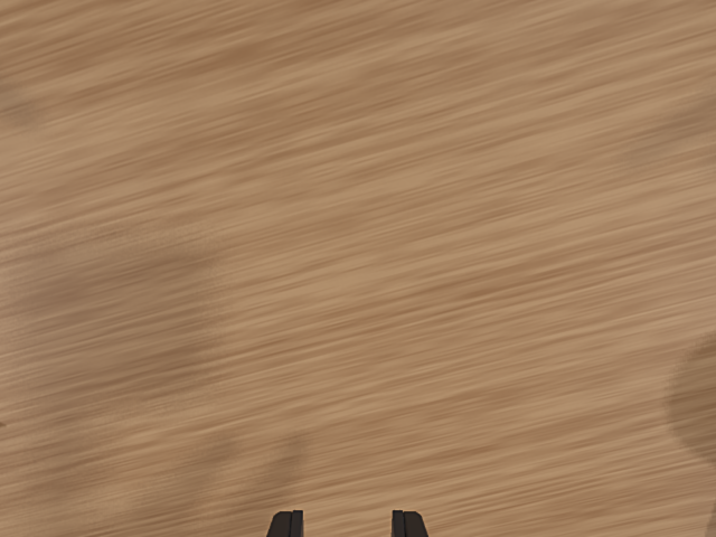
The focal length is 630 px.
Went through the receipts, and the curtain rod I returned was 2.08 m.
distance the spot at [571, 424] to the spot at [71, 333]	0.13 m
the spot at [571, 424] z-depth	0.17 m
